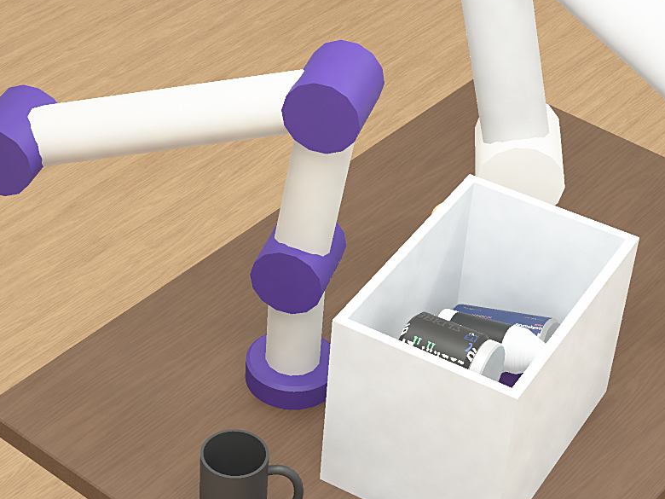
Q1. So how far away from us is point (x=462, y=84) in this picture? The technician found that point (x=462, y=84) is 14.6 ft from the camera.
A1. That's 14.6 ft.

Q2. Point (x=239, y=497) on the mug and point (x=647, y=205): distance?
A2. It comes to 3.1 ft.

